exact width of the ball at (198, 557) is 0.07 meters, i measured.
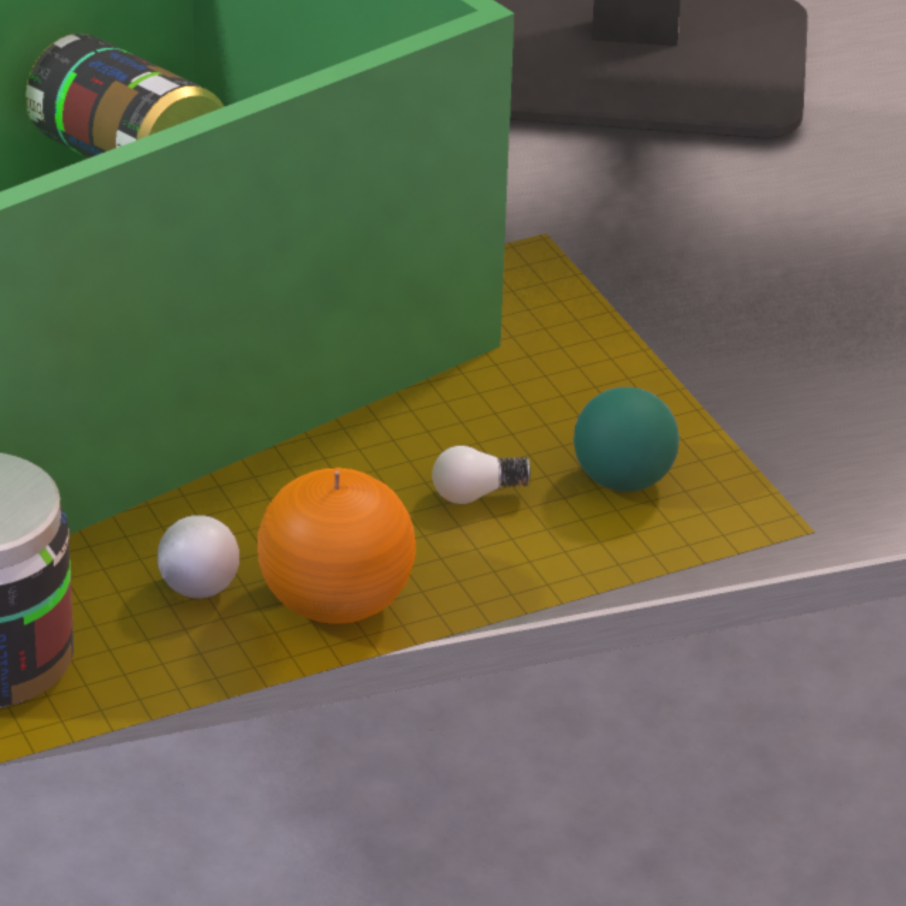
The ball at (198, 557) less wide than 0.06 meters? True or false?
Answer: False.
